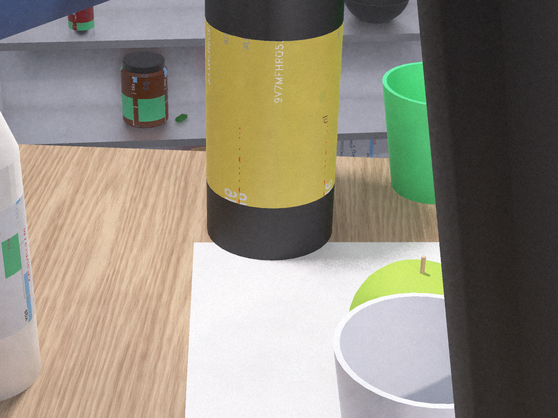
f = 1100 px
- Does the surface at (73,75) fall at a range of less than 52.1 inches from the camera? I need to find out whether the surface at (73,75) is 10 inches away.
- nope
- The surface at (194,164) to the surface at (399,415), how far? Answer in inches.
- 16.8 inches
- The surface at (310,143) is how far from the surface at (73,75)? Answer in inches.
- 60 inches
